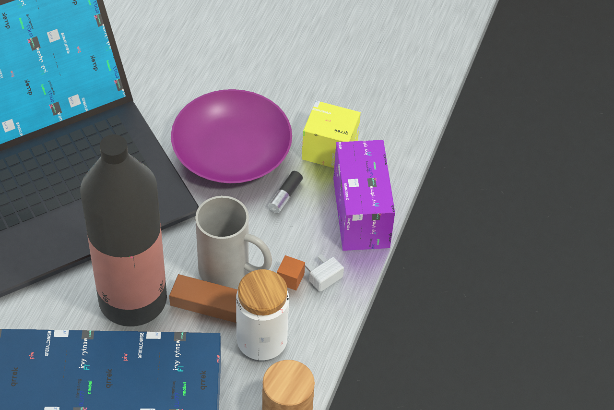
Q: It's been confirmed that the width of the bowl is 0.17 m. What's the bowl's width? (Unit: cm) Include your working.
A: Actual size = 17.0 cm (your figure)
No estimate is needed, so the answer is 17.0 cm.
